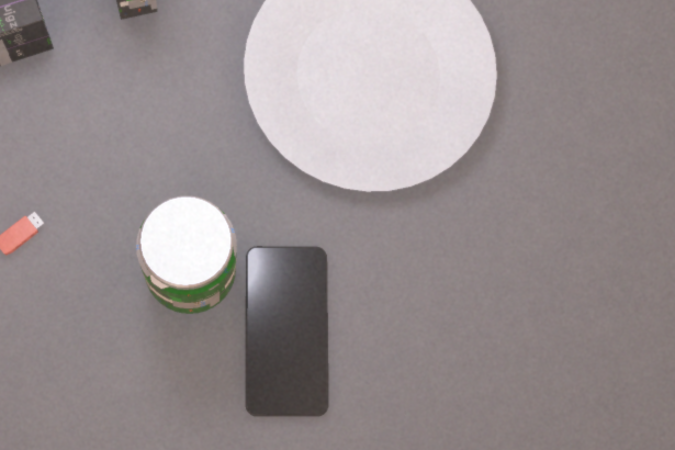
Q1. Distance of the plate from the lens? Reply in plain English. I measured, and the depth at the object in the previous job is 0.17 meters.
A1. The camera is separated from the plate by 1.28 meters.

